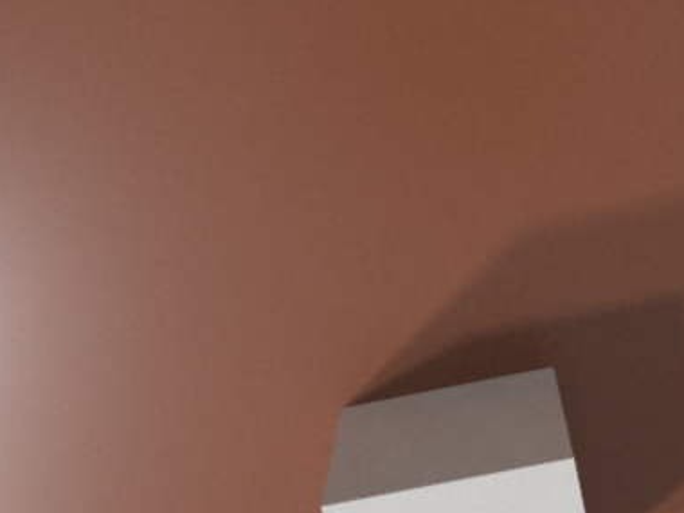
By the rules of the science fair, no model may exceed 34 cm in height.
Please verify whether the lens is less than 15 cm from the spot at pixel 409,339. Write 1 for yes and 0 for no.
0
